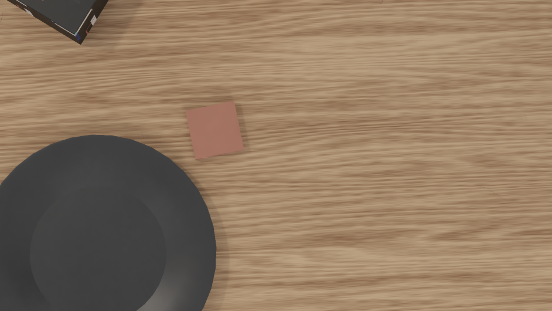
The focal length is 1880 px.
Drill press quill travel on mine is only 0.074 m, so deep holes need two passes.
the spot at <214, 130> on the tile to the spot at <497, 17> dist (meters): 0.31
